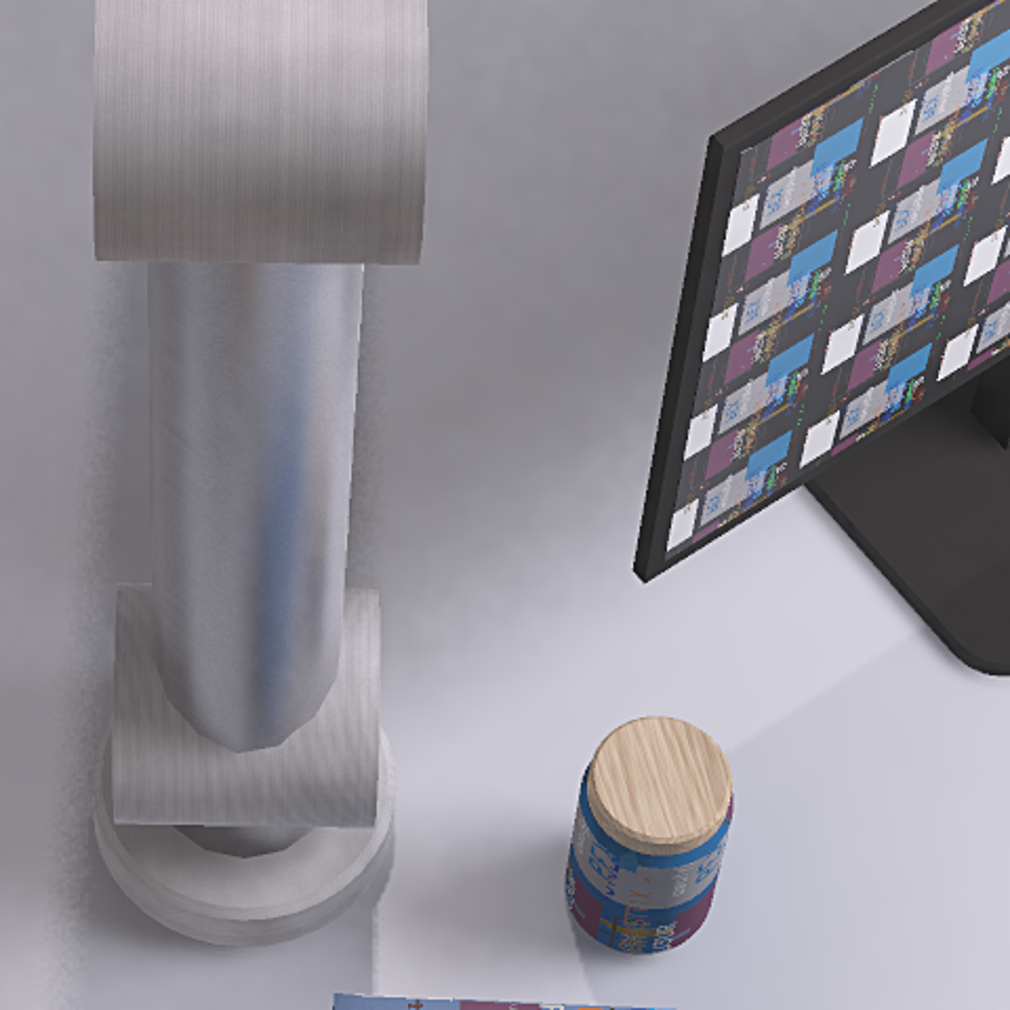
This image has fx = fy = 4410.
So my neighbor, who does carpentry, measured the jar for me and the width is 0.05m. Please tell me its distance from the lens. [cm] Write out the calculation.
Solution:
Physical size = 5.0 cm (from the question)
Edge pixels: (576, 822), (723, 848)
Size in pixels = √((723 − 576)² + (848 − 822)²) = 149 px
Depth = focal length × physical size ÷ size in pixels = 4410 × 5.0 ÷ 149 = 148.0 cm
